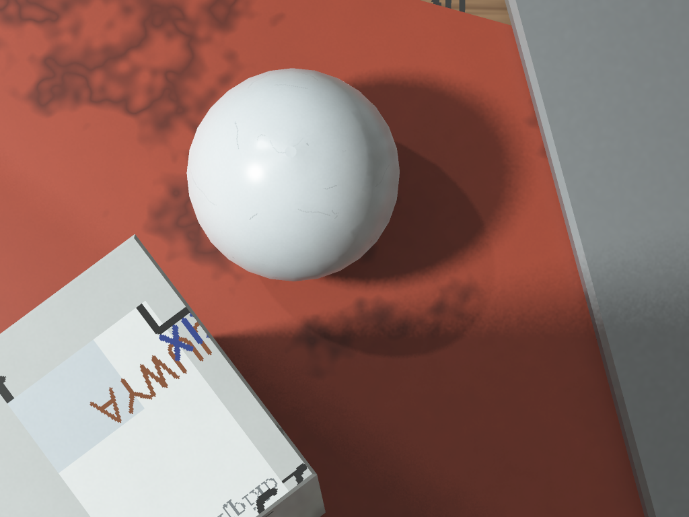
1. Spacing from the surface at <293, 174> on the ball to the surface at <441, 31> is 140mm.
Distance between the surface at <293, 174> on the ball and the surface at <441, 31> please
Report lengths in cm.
14 centimeters
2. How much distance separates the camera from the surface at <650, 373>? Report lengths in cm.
90.6 centimeters
